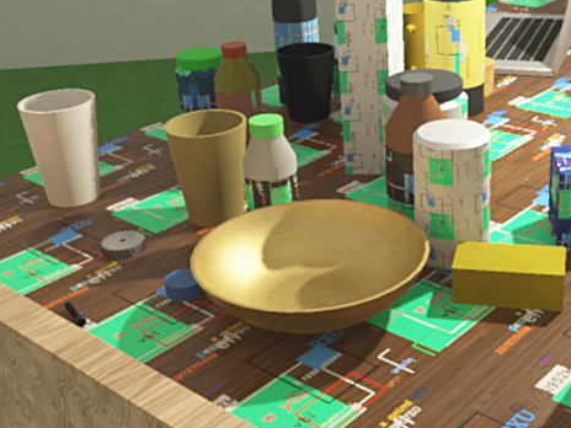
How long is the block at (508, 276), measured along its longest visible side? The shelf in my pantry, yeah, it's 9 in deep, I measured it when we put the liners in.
3.5 in
